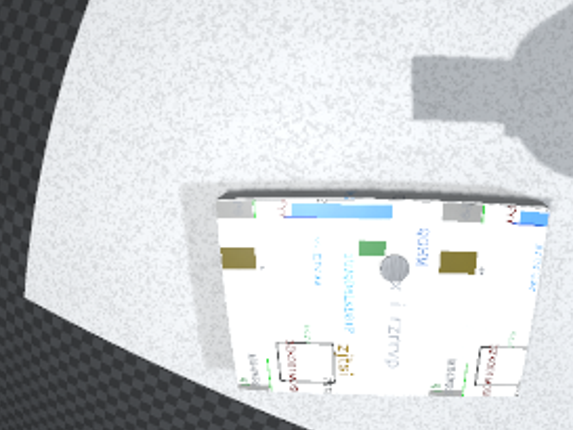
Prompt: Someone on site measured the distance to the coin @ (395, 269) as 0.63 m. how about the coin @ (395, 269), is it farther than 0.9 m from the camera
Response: No.

